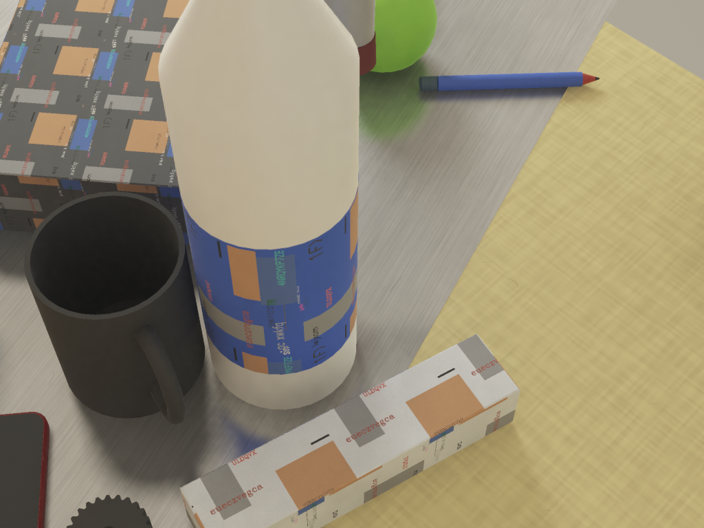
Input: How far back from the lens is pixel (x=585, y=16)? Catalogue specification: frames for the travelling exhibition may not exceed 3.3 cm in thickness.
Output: The depth is 85.8 cm.
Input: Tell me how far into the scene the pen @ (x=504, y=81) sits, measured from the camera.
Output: Roughly 80.4 cm from the viewpoint.
